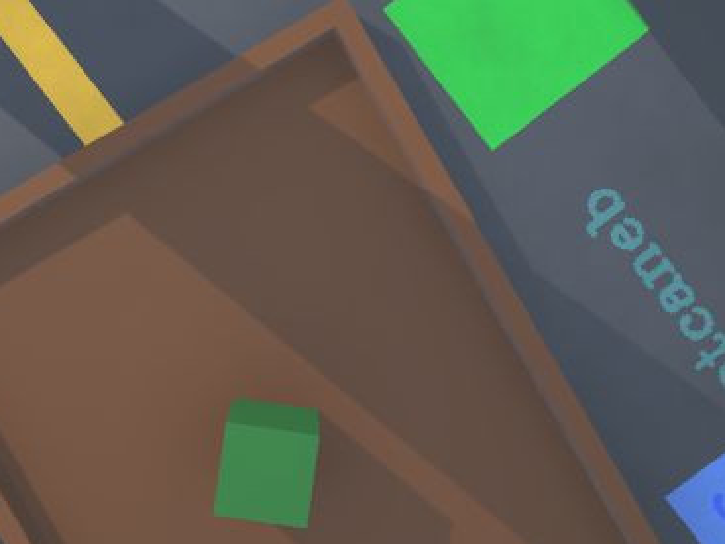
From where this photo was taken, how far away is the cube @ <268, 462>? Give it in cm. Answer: Relative to the camera, the cube @ <268, 462> sits at a depth of 22.9cm.
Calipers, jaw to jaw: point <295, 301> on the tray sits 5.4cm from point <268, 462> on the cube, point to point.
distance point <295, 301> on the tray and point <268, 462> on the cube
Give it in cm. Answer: Taking depth into account, point <295, 301> on the tray and point <268, 462> on the cube are 5.4cm apart.
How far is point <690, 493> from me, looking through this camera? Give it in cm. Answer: The depth at point <690, 493> is 27.6cm.
